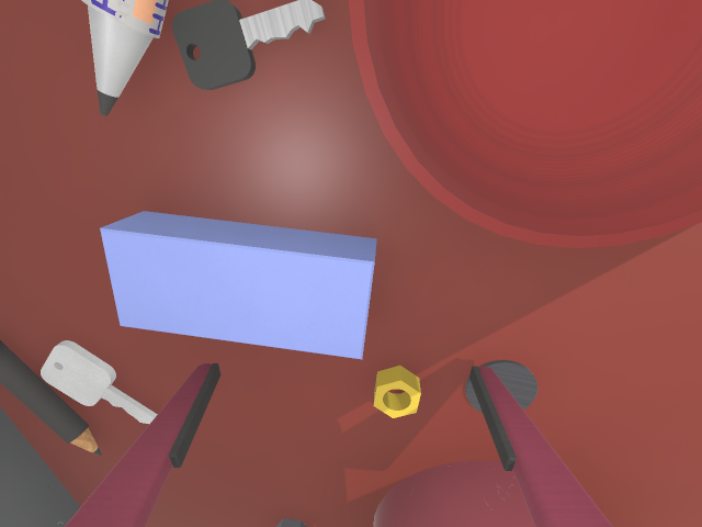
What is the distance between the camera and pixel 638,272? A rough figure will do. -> 0.11 m.
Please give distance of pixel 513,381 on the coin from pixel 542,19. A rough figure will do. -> It comes to 0.11 m.
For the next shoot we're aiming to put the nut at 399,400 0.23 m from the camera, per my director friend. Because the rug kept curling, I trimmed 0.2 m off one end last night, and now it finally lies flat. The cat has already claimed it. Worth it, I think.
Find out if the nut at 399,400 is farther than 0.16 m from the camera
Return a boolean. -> False
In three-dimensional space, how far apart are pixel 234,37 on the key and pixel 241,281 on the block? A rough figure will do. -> Close to 0.07 m.
